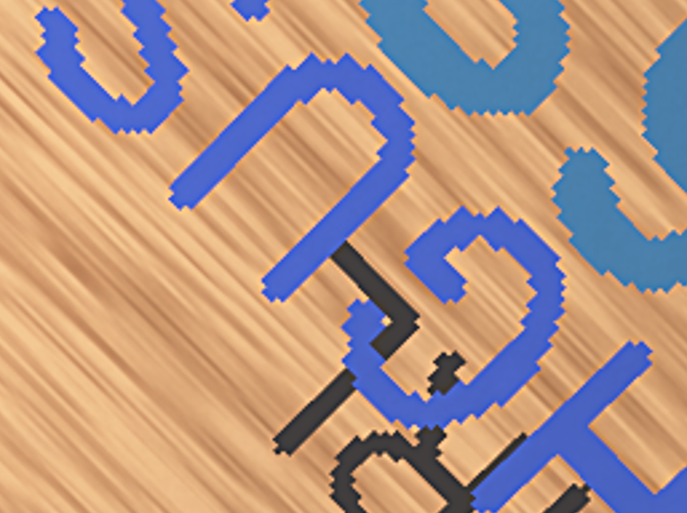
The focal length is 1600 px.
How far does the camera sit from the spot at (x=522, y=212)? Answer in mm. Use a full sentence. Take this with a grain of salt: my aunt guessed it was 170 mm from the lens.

The spot at (x=522, y=212) is at a depth of 152 mm.

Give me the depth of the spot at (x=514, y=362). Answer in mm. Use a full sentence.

The range from the camera to the spot at (x=514, y=362) is 152 mm.

